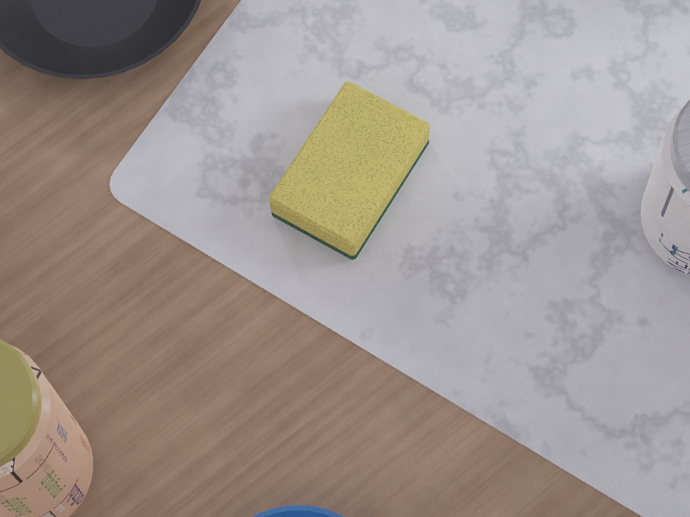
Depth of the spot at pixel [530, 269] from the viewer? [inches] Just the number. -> 39.6
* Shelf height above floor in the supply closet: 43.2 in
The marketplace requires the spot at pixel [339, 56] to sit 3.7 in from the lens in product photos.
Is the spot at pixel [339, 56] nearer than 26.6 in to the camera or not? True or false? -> False.
